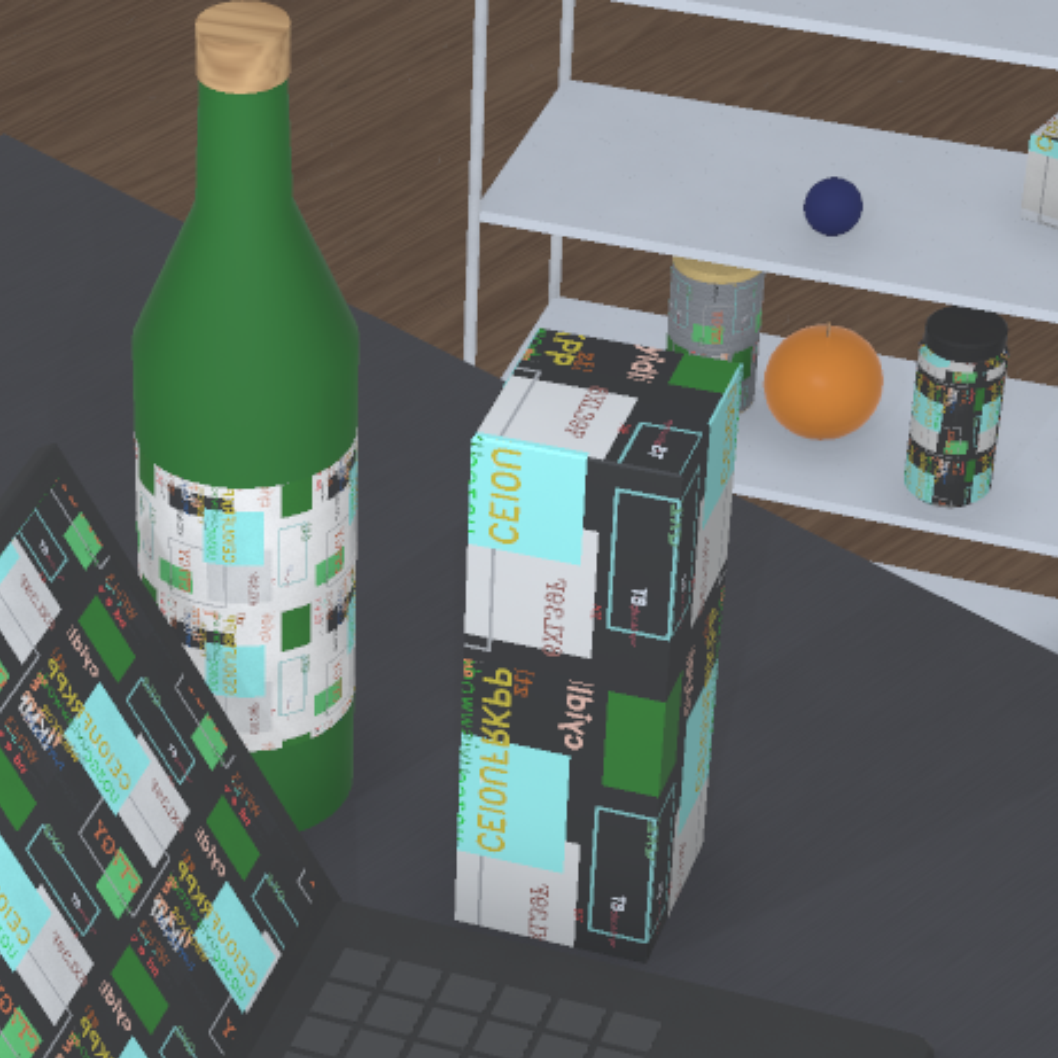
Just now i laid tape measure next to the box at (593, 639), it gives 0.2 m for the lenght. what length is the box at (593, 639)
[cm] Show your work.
Real size = 20.0 cm, as given
So the length is 20.0 cm.
